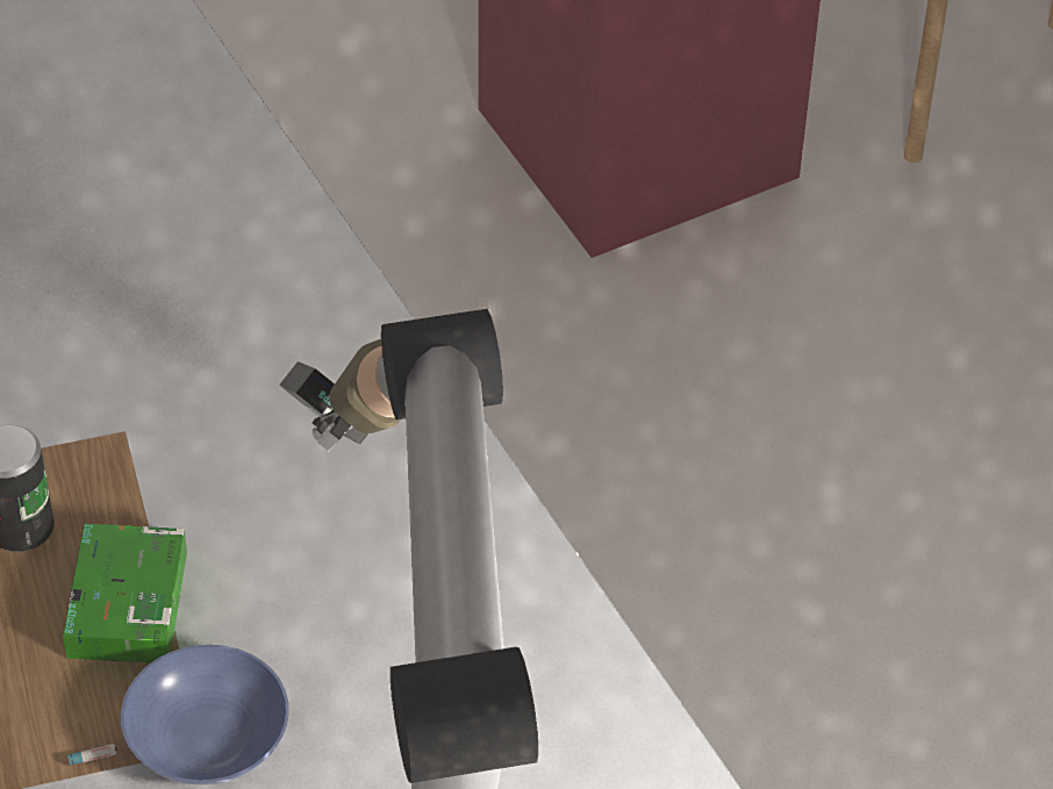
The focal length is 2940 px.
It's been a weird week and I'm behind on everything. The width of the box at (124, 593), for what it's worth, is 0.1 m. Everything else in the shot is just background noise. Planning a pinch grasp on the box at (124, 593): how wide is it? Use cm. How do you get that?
Actual size ~ 10.0 cm (given)
No estimate is needed, so the answer is 10.0 cm.
